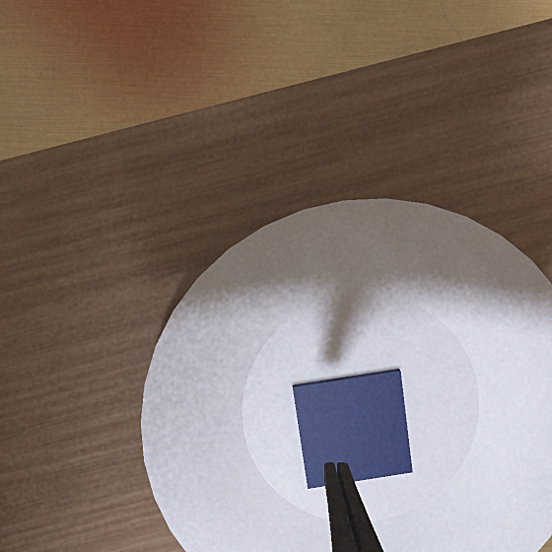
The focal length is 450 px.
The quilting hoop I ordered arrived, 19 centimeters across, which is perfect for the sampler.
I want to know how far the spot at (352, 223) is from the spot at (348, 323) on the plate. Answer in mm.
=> about 52 mm
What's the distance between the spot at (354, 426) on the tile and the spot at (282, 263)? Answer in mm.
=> about 92 mm
